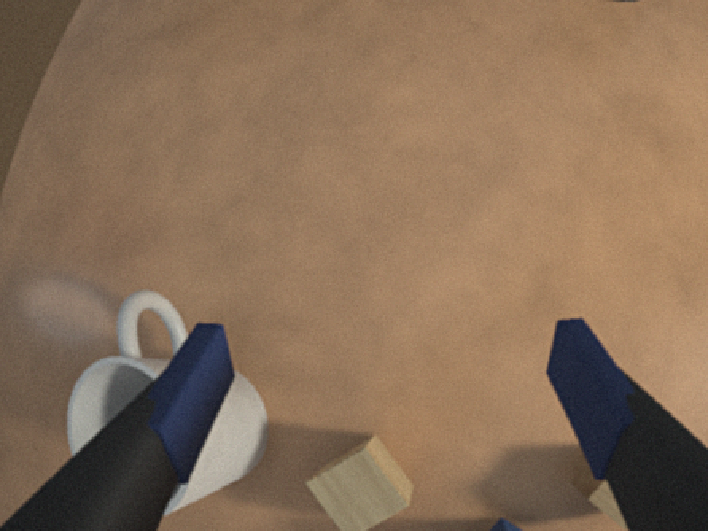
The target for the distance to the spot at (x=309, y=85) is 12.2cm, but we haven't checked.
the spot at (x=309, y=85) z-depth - 27.5cm
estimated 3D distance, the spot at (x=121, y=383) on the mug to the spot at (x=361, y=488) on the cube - 12.9cm
